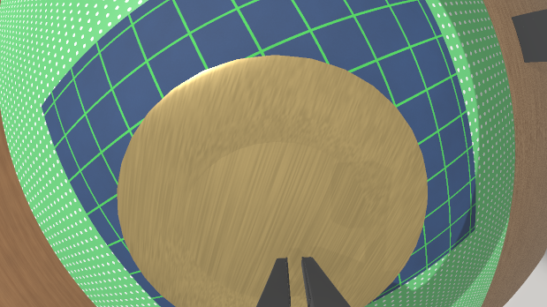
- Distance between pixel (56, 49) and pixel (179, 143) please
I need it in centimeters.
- Approximately 15.6 cm
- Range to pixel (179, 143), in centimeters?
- Approximately 11.3 cm
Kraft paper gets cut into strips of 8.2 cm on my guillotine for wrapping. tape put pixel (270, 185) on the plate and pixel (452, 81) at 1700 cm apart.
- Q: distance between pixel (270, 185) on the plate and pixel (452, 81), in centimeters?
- I think there's been a mix-up: it looks like 16.1 cm, not 1700 cm.
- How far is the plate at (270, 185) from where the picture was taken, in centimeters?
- Approximately 12.7 cm
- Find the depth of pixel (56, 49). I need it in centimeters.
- Approximately 10.2 cm
